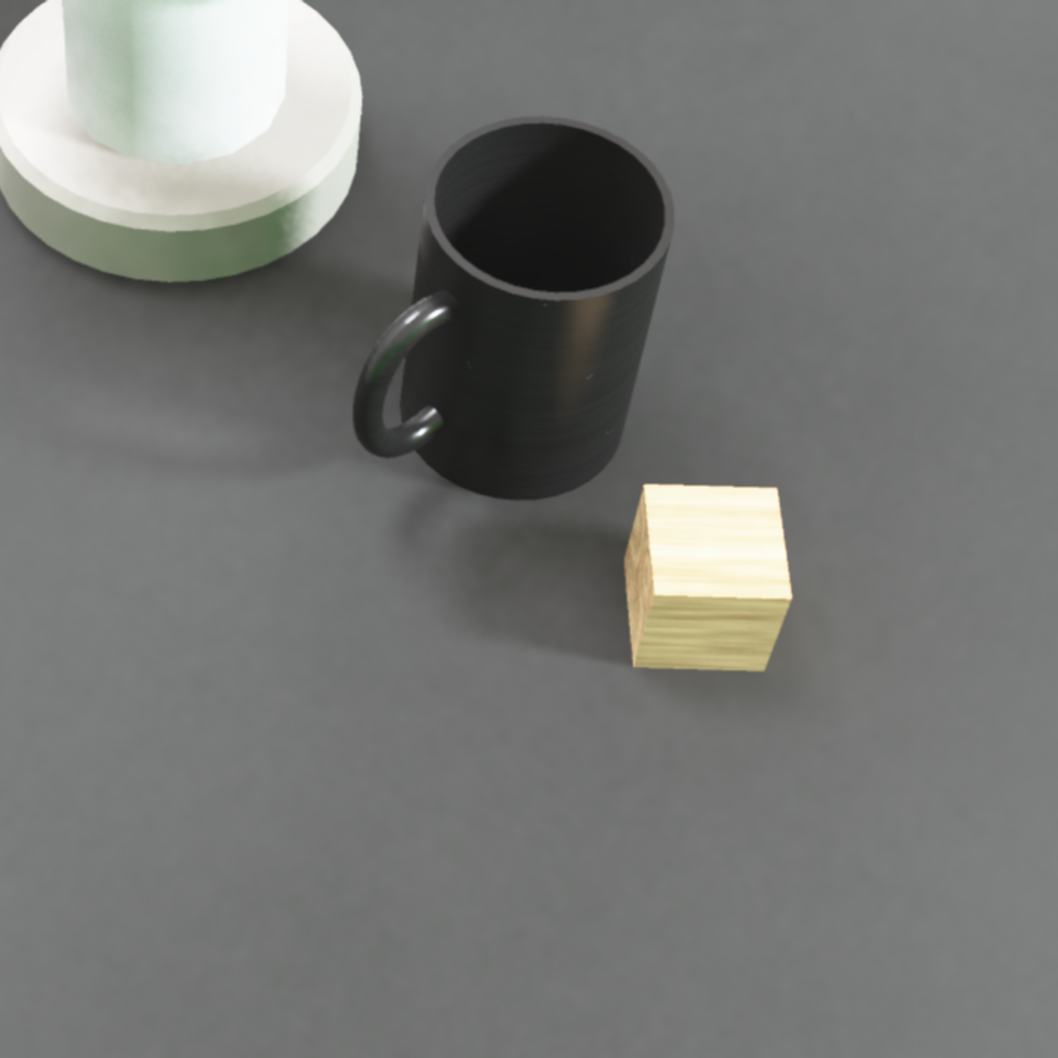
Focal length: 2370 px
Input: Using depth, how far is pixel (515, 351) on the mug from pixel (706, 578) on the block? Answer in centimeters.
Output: 9.3 cm
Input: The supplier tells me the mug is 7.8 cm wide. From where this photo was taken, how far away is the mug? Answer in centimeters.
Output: 74.7 cm
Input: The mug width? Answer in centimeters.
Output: 7.8 cm
